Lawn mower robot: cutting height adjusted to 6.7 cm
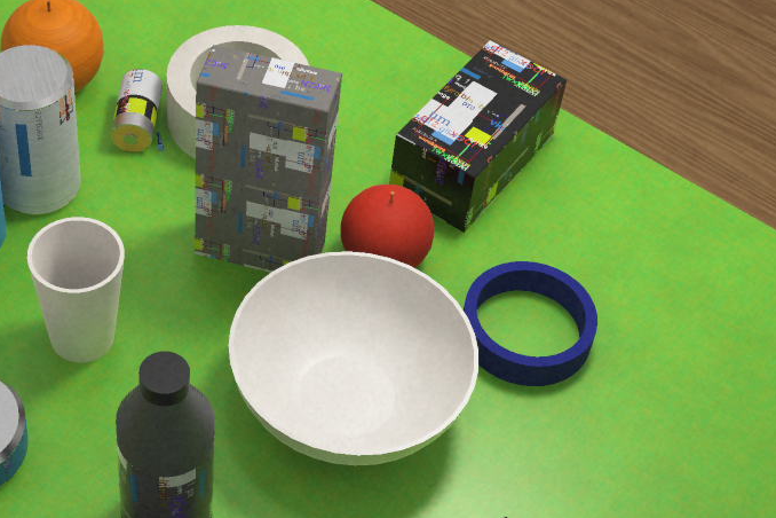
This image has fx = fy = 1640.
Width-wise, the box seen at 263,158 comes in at 9.5 cm.
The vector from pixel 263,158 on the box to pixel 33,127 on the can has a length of 17.1 cm.
